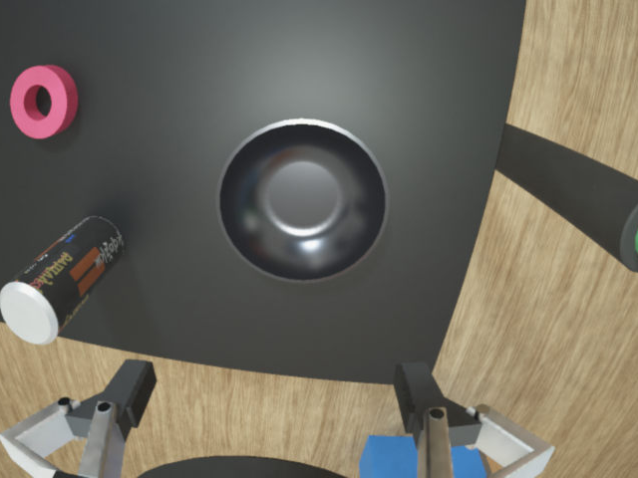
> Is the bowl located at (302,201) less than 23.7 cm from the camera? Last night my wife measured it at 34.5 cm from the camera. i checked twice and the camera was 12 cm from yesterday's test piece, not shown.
nope
